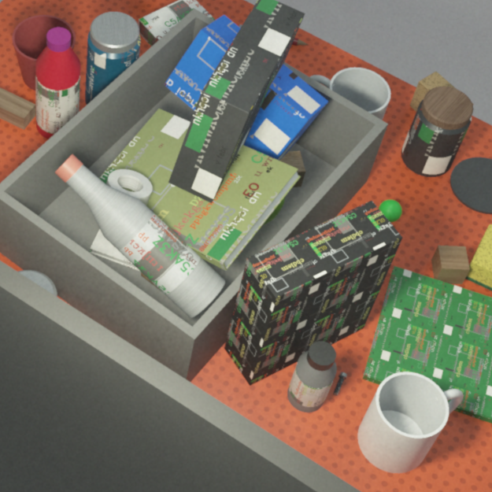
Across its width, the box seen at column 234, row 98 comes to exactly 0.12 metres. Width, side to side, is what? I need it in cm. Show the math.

Actual size = 12.0 cm (as stated)
No estimate is needed, so the answer is 12.0 cm.
